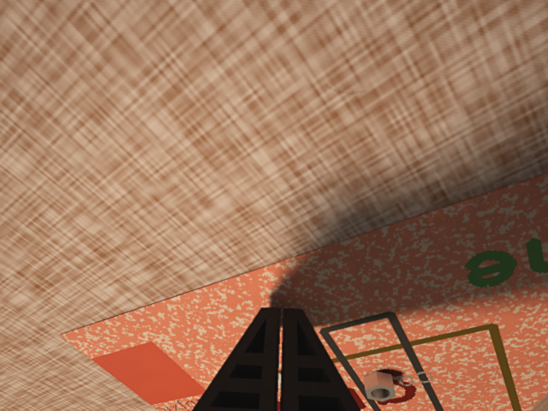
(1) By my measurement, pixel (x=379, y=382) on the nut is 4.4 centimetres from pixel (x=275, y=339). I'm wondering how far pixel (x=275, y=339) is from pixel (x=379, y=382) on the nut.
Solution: Using the given value, 4.4 centimetres.
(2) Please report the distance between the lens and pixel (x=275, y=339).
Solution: That's 8.2 centimetres.
